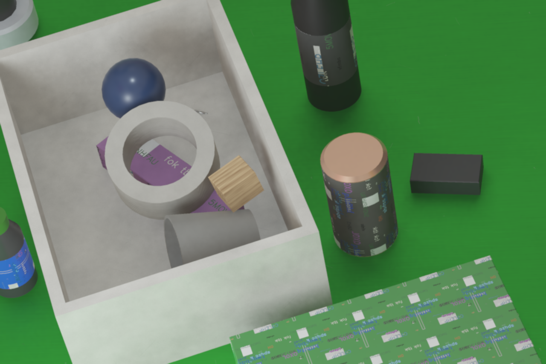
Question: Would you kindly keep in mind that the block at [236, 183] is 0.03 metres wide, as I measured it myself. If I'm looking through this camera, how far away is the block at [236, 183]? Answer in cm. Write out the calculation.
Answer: True size = 3.0 cm (given)
Edge pixels: (218, 196), (253, 171)
Size in the image = sqrt((253 - 218)**2 + (196 - 171)**2) = 43 px
Focal length ~ 1910 px
Distance = focal length * true size / size in the image = 1910 * 3.0 / 43 = 133.3 cm
